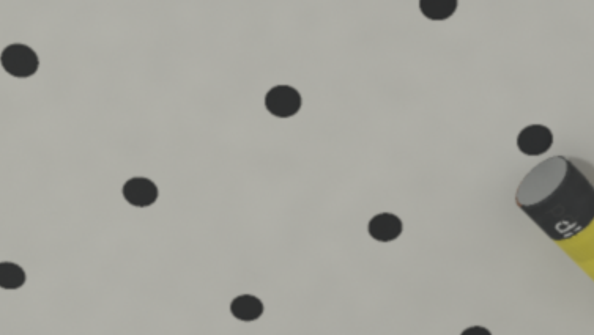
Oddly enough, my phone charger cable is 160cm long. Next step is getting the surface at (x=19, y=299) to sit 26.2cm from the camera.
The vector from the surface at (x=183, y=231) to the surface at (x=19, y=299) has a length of 4.2cm.
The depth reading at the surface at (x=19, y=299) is 27.7cm.
